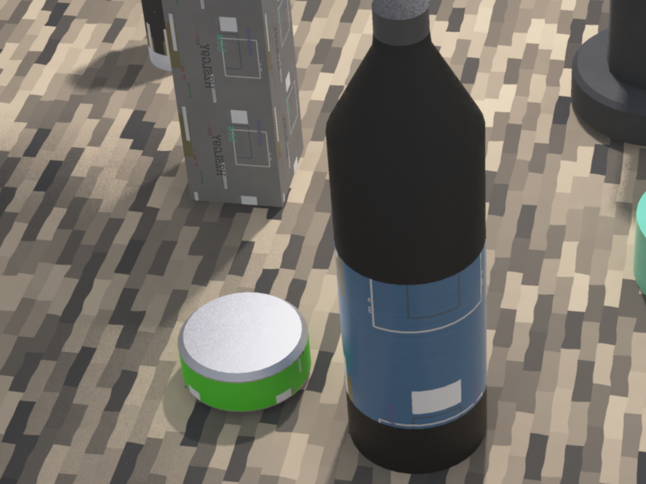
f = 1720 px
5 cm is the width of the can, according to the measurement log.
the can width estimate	5 cm.
